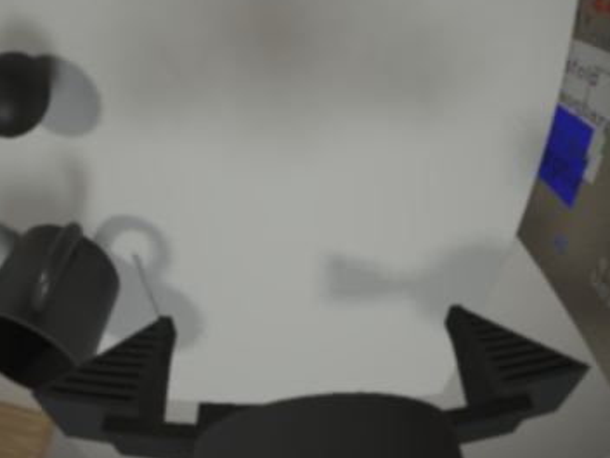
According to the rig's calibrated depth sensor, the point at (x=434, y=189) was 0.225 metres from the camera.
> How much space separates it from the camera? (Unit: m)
0.225 metres
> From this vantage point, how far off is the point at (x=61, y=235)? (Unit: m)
0.177 metres
